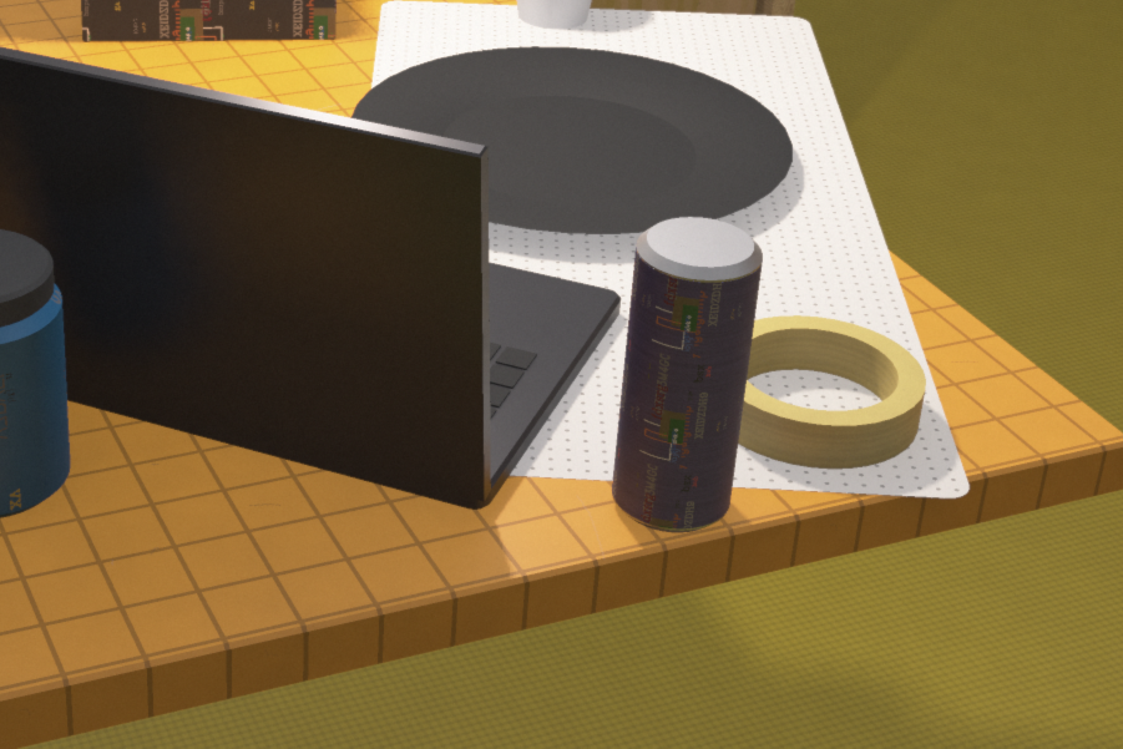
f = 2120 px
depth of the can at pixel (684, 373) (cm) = 89.5
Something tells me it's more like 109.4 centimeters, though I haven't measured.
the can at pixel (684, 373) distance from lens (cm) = 89.5
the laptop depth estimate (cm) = 91.7
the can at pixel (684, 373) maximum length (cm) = 14
